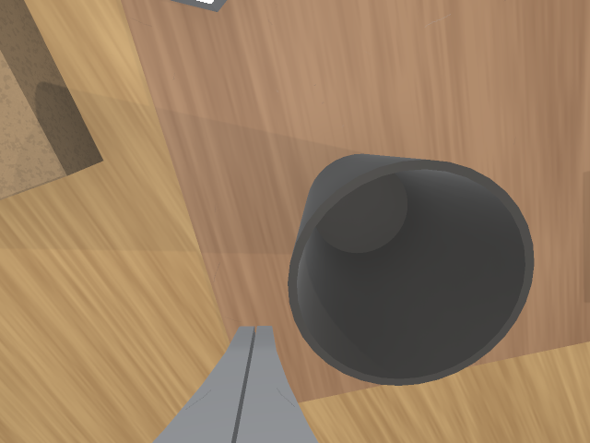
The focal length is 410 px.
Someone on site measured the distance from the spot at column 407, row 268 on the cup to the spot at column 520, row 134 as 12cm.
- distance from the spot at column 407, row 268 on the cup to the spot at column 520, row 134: 12cm
